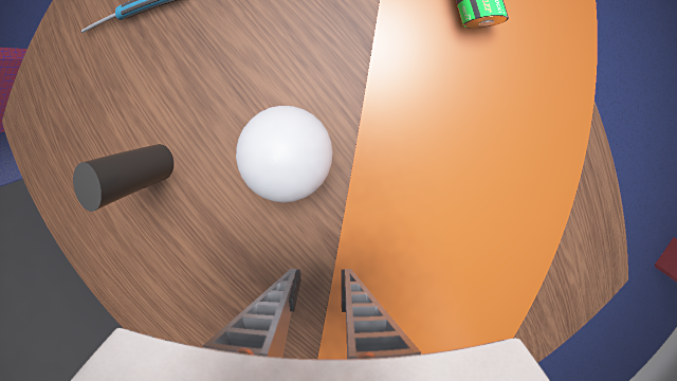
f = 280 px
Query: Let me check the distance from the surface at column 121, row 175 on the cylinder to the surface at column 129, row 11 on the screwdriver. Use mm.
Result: 141 millimeters or so.
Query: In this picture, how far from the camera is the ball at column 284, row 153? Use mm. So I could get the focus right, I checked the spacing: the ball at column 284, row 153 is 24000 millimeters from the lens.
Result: It looks closer to 133 millimeters, so I'd double-check that 24000 millimeters.
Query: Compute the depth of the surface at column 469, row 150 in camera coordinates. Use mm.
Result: Maybe 184 millimeters.
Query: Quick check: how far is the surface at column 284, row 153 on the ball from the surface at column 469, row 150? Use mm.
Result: About 131 millimeters, straight-line.
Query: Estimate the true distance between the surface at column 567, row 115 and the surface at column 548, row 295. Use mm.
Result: The distance is about 181 millimeters.
